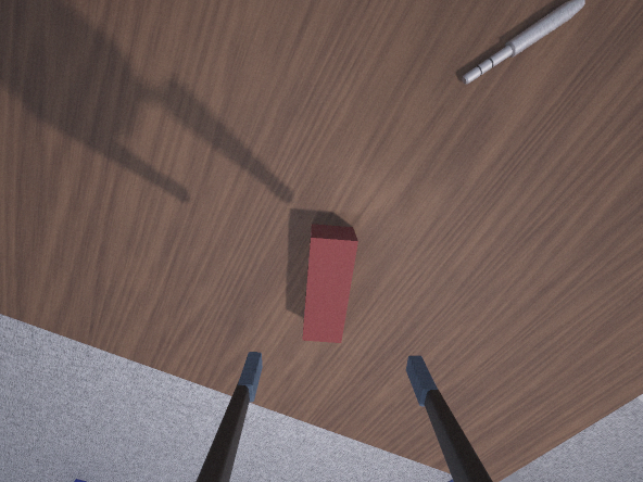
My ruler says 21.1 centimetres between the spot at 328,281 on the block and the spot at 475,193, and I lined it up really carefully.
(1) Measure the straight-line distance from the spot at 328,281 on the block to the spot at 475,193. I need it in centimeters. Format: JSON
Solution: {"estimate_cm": 21.1}
